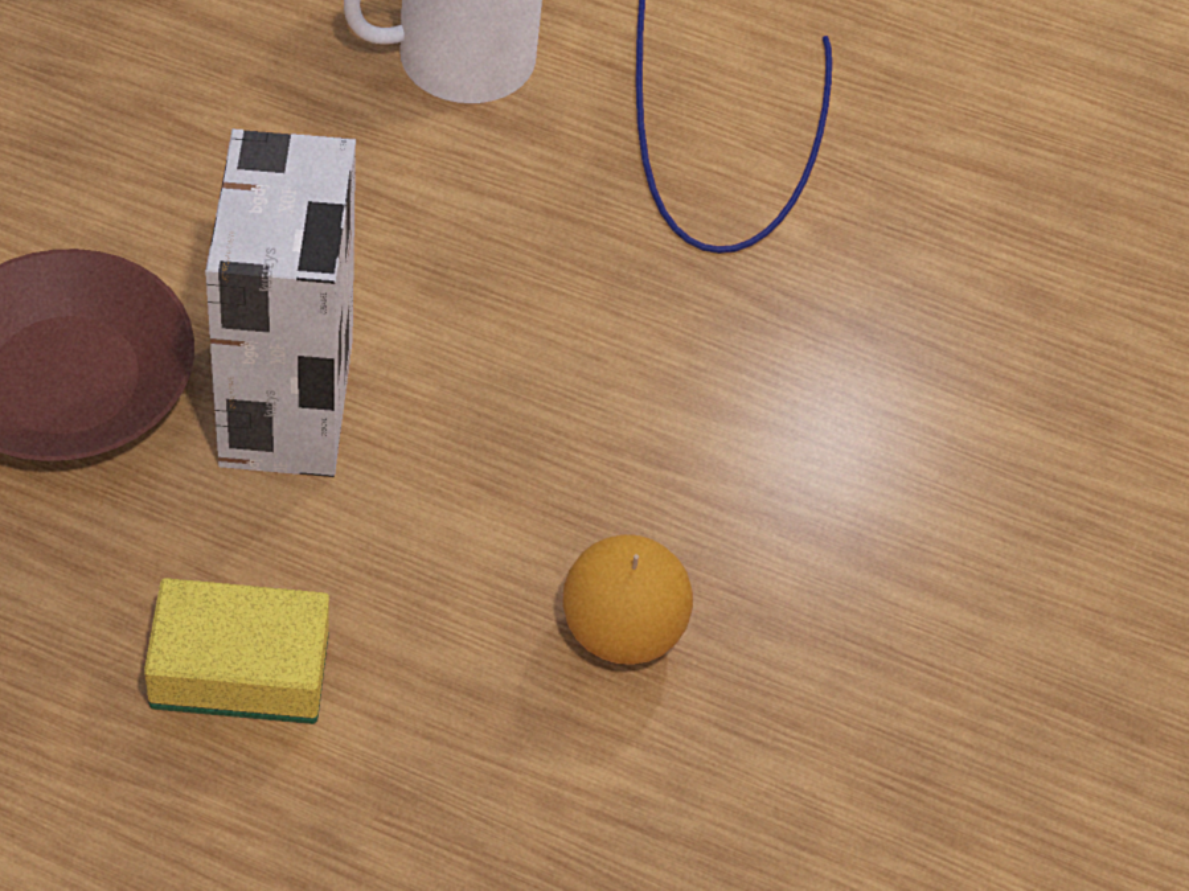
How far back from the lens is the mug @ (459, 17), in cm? Around 133.7 centimeters.
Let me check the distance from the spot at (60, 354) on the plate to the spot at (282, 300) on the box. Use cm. Around 20.9 centimeters.
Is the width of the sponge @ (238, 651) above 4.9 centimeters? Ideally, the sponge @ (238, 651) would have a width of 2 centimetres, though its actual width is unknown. Yep.
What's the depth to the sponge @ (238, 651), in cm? Around 111.4 centimeters.
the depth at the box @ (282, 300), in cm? Around 110.4 centimeters.
